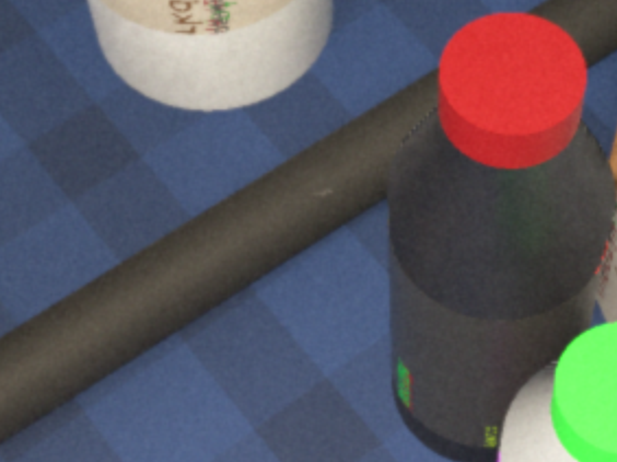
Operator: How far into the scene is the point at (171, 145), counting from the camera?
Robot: Maybe 521 millimeters.
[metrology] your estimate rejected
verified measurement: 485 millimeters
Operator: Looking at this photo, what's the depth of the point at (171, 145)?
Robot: It's 485 millimeters.
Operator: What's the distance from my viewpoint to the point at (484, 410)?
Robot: The depth is 401 millimeters.
